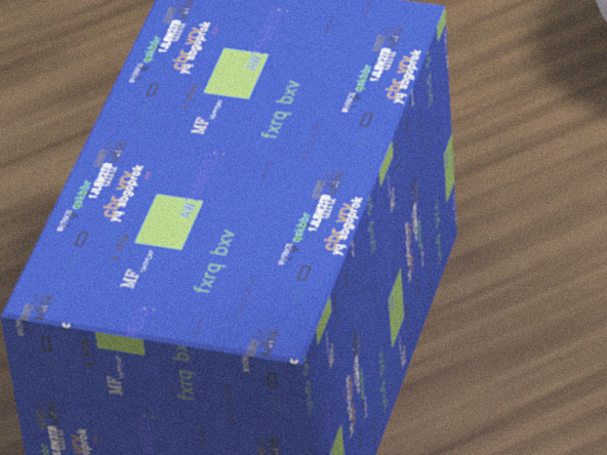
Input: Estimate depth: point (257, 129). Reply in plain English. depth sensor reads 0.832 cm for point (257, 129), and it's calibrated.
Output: That 0.832 cm doesn't fit this picture. I'd estimate 0.832 m.
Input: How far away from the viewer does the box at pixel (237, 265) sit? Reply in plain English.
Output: Around 0.798 m.
